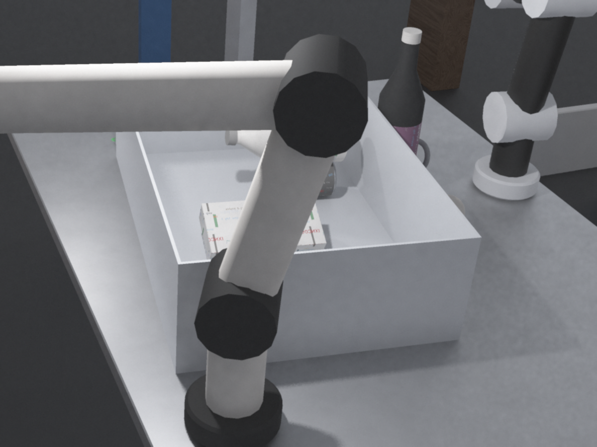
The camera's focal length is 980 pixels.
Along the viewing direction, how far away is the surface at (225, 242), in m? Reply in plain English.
Roughly 1.45 meters.
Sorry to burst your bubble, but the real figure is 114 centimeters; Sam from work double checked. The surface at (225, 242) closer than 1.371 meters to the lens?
yes
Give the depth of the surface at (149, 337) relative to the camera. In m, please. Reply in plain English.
1.034 meters from the camera.
